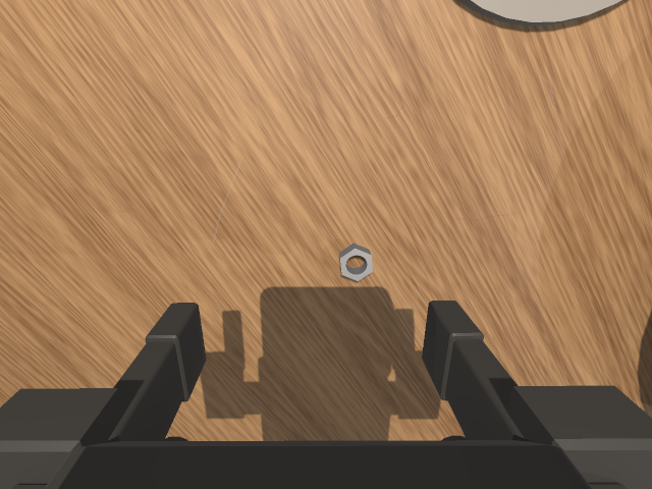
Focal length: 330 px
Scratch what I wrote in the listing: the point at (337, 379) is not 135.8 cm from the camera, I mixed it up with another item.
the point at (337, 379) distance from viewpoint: 16.6 cm
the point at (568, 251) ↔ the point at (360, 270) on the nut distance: 8.7 cm
